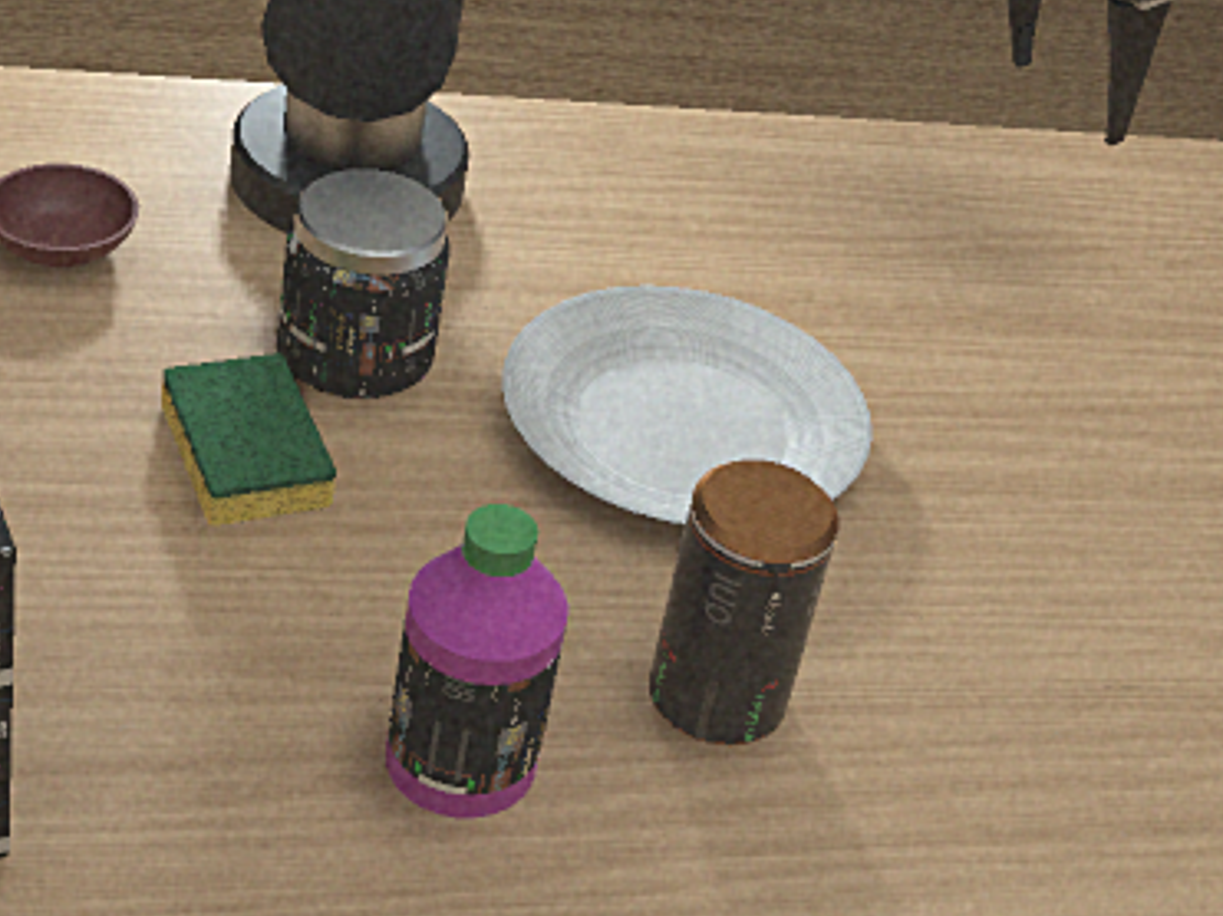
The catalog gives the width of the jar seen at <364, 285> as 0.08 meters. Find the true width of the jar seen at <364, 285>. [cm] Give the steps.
Real size = 8.0 cm, as given
No estimate is needed, so the answer is 8.0 cm.
